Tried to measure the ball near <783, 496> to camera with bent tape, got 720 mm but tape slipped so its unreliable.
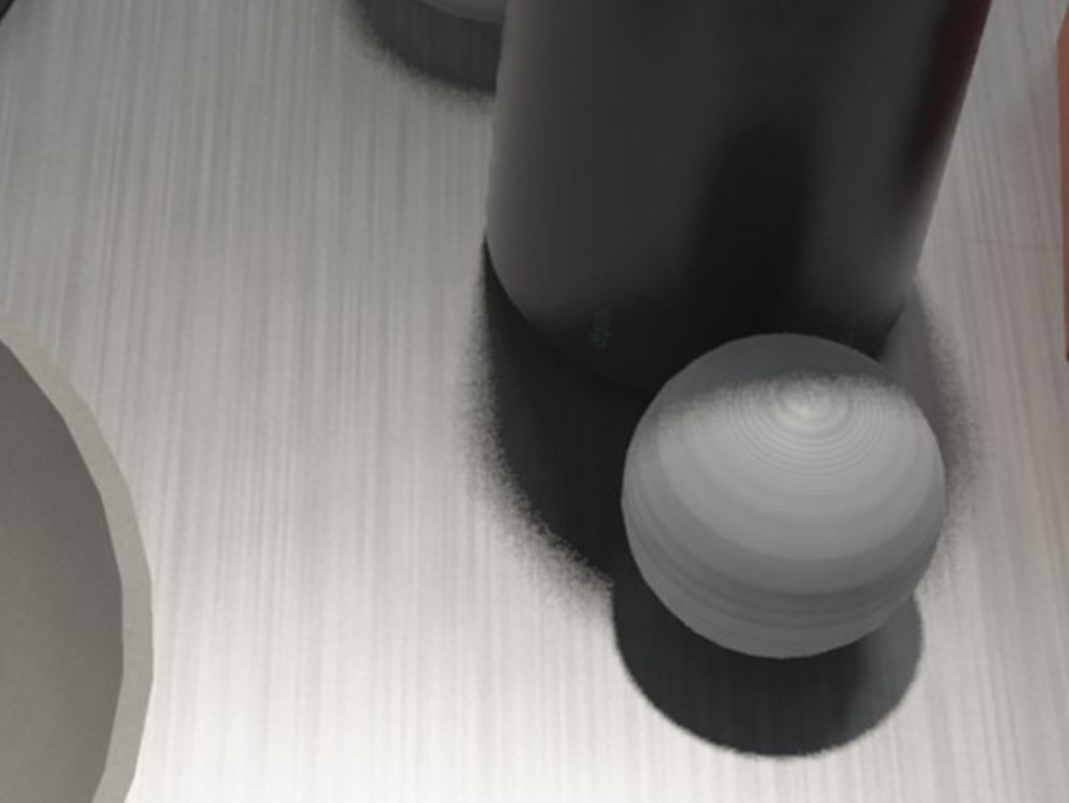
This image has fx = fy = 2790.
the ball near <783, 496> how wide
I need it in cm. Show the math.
Depth: about 33.6 cm
Edges: (622, 496), (944, 496)
Size in the image = 944 - 622 = 322 px
Physical size = depth * size in the image / focal length = 33.6 * 322 / 2790 = 3.9 cm
